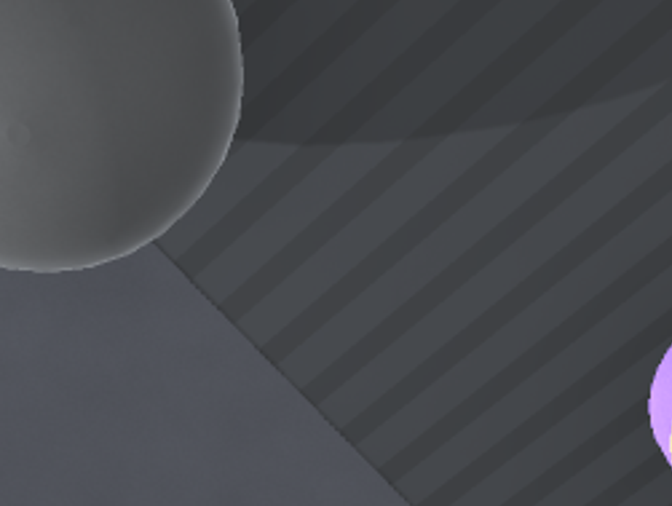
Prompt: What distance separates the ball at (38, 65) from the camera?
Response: Approximately 18.6 cm.

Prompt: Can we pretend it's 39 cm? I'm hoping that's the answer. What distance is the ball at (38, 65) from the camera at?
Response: Approximately 18.6 cm.

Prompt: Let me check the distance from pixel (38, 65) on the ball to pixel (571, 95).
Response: Approximately 11.8 cm.

